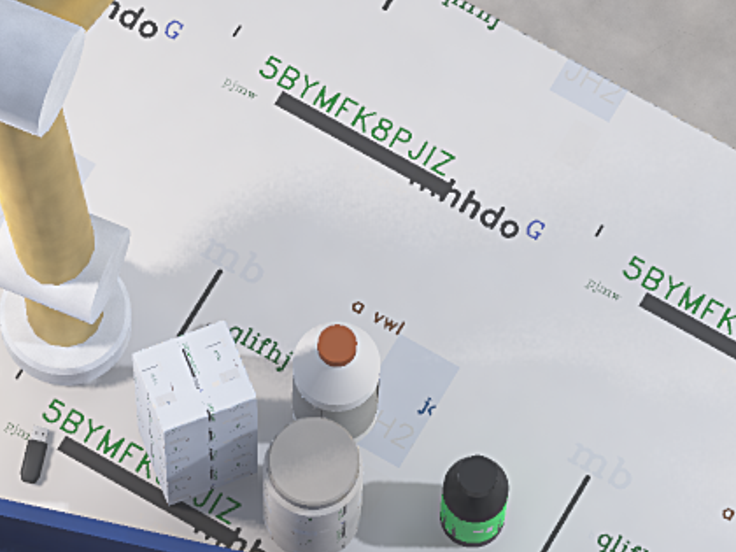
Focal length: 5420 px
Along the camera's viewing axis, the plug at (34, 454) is 423 cm out.
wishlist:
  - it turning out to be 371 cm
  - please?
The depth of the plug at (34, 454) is 423 cm.
